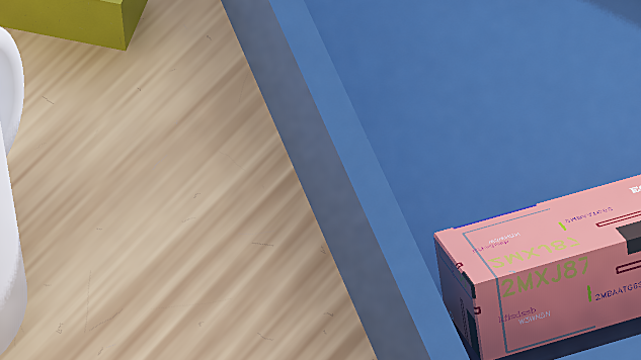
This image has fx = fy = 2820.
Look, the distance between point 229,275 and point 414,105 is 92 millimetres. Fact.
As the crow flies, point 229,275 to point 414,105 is 92 millimetres.
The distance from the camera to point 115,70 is 963 millimetres.
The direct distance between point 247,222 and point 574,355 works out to 152 millimetres.
